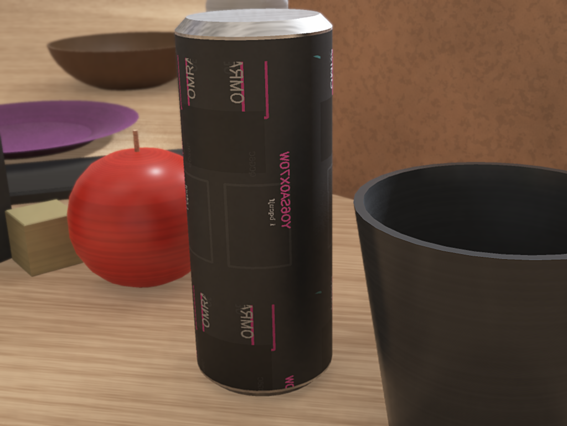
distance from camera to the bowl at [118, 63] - 803 mm
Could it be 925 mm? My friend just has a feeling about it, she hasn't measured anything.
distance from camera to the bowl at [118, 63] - 803 mm
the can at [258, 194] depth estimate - 250 mm
